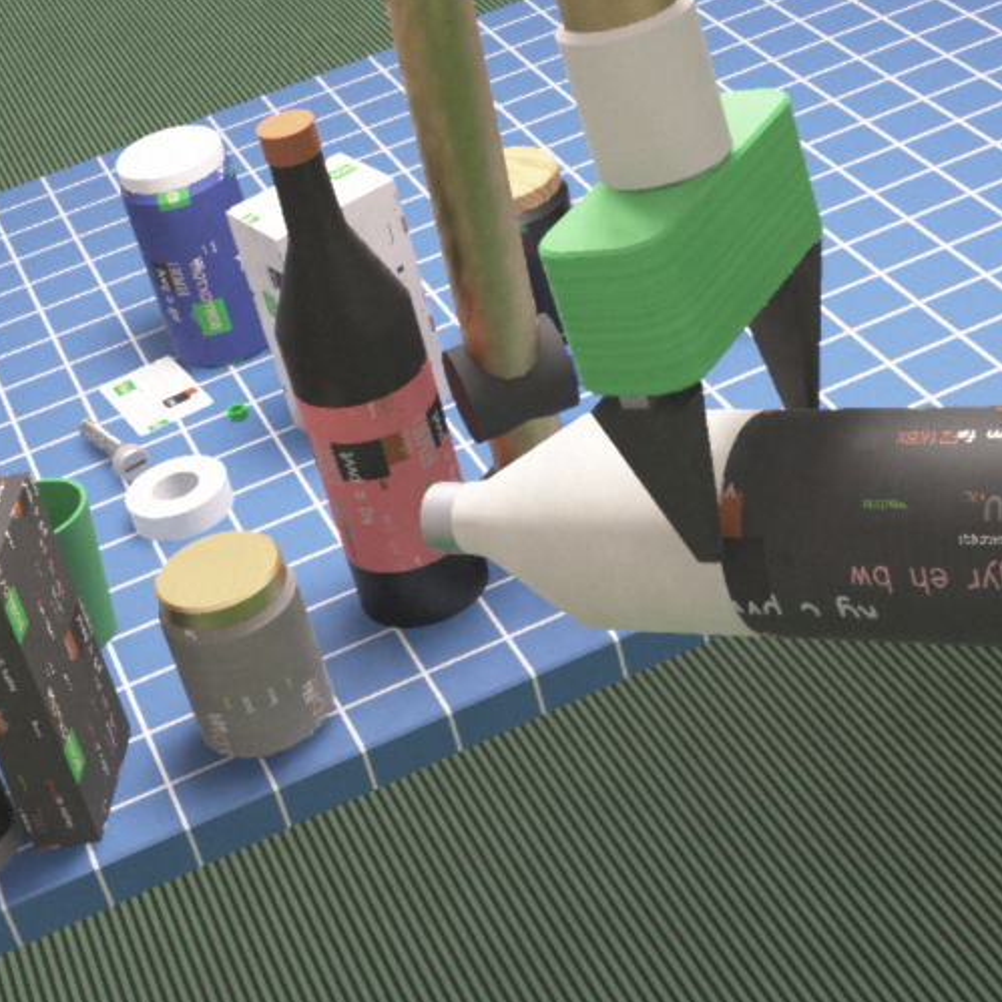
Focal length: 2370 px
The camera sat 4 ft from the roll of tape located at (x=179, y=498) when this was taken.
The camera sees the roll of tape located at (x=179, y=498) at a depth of 4 ft.
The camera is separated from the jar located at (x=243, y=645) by 3 ft.
